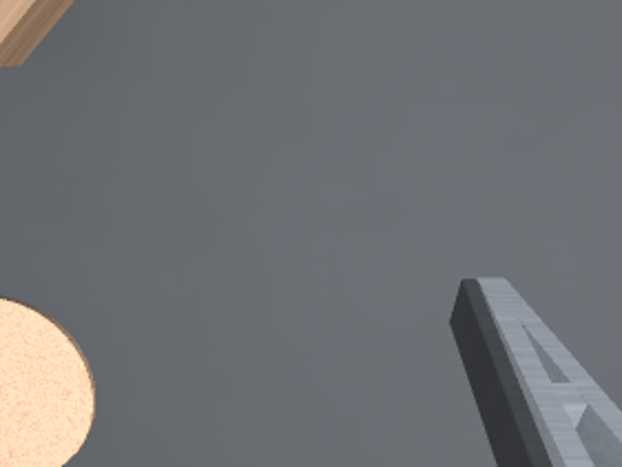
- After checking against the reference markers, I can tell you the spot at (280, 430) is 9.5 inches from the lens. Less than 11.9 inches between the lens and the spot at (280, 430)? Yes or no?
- Yes.
